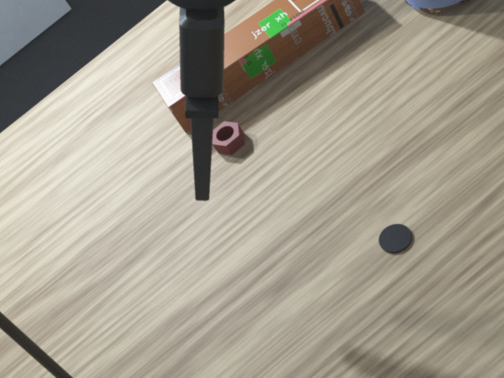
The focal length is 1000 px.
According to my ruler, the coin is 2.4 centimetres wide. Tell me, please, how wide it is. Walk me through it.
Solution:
Real size ≈ 2.4 cm, as given
No estimate is needed, so the answer is 2.4 cm.
